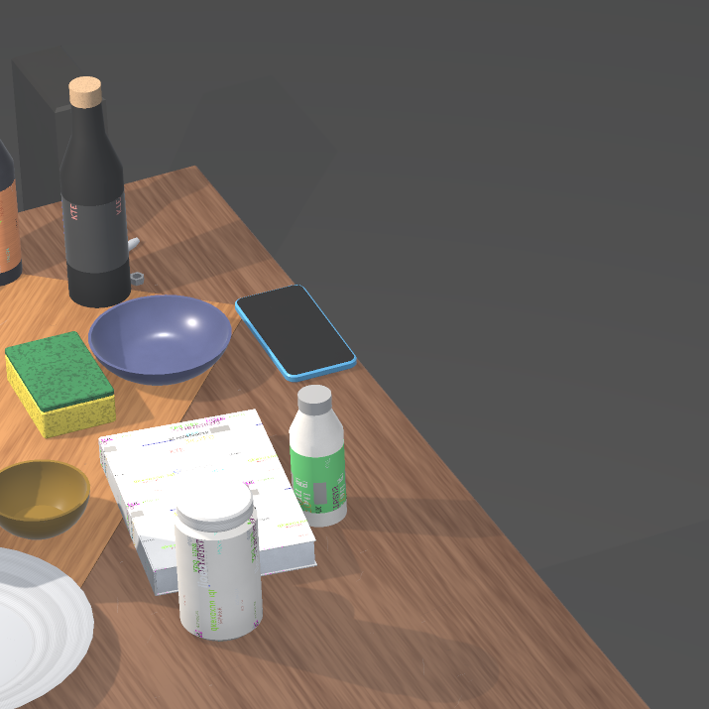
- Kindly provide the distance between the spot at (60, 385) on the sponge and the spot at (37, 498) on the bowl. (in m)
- approximately 0.14 meters
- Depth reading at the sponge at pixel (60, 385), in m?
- approximately 4.9 meters
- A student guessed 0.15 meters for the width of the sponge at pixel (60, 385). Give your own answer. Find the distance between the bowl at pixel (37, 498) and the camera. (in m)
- approximately 4.79 meters
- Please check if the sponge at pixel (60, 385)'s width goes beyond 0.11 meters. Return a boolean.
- false
